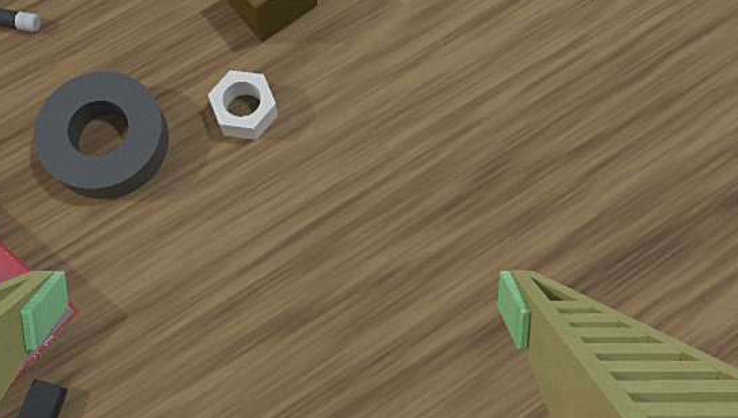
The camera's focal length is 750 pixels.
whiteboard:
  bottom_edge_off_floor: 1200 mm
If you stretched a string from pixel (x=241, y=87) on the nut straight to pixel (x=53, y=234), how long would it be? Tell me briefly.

Measured in 3D, the distance from pixel (x=241, y=87) on the nut to pixel (x=53, y=234) is 127 mm.

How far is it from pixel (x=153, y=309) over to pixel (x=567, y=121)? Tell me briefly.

A straight line from pixel (x=153, y=309) to pixel (x=567, y=121) would be 247 mm long.

